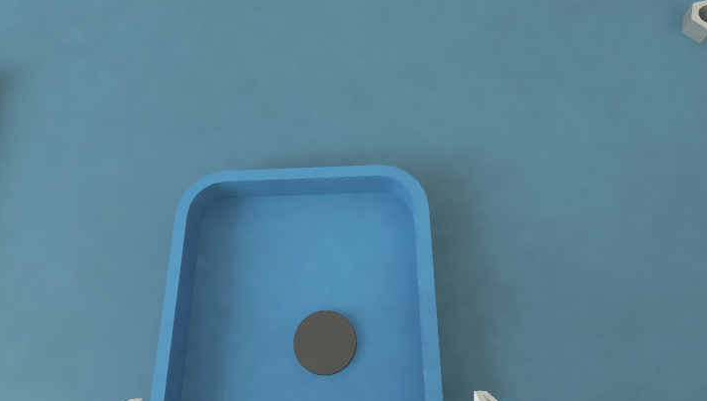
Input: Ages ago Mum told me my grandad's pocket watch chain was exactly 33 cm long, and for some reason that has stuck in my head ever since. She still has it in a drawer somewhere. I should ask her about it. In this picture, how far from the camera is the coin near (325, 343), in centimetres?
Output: 18.9
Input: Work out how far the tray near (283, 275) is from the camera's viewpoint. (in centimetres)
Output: 20.2
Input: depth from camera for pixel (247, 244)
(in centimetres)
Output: 20.8
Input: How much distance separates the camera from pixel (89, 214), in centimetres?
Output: 22.1
